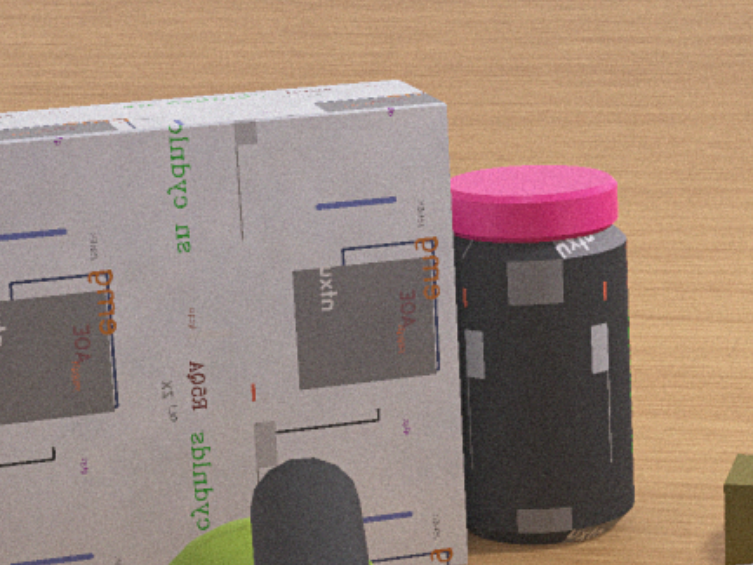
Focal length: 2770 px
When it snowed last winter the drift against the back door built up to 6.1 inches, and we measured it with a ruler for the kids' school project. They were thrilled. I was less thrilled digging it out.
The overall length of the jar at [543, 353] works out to 4.8 inches.
